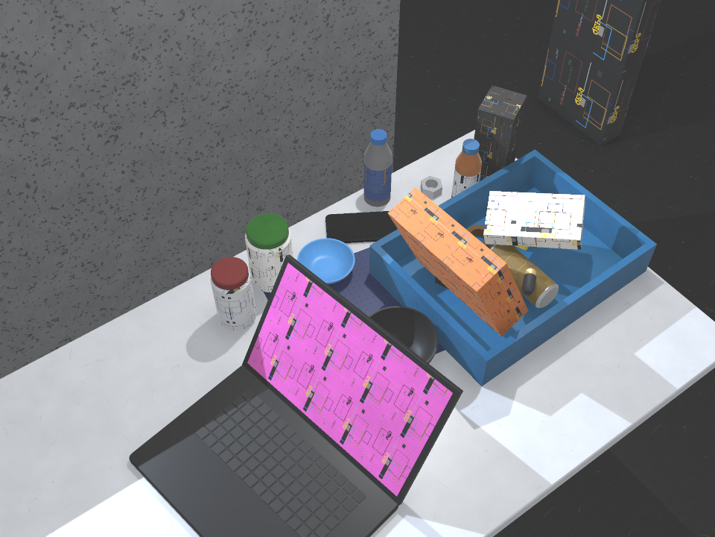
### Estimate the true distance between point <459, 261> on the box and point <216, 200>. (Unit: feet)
2.5

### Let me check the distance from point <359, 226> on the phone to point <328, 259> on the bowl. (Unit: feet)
0.3

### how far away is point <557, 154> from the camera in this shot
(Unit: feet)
9.2

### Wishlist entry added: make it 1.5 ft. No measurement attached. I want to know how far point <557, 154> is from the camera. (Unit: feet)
9.2

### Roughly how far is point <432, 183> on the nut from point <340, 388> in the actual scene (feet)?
1.8

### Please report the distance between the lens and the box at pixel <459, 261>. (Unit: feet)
4.4

